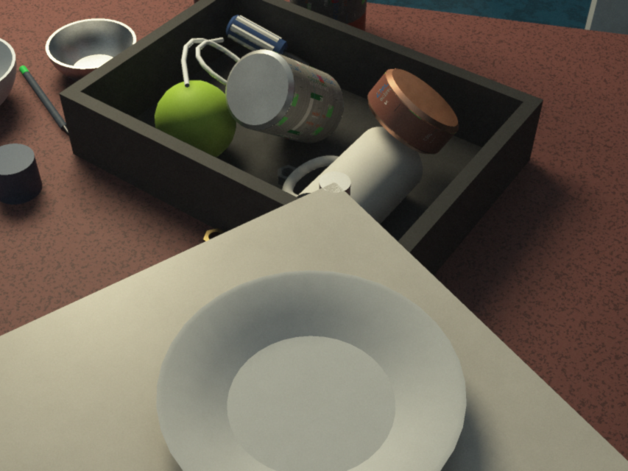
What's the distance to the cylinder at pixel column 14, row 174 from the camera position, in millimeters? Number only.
852
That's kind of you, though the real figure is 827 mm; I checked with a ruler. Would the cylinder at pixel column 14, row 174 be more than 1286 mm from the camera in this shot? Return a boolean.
false
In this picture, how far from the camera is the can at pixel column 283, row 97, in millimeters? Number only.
805
